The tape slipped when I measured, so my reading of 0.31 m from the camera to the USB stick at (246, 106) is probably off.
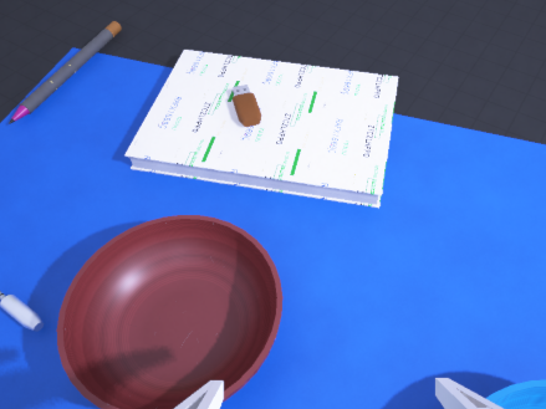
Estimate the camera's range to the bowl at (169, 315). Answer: Around 0.284 m.
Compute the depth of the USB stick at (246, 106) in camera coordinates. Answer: Around 0.36 m.
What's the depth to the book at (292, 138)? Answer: Roughly 0.349 m from the viewpoint.
